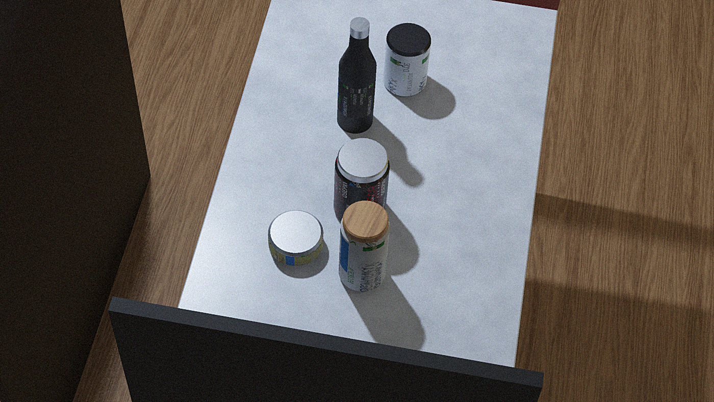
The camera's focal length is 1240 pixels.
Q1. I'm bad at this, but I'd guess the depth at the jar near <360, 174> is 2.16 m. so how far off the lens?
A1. Its depth is about 1.84 m.

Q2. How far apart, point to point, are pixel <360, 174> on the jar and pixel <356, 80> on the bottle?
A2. Roughly 0.18 m.

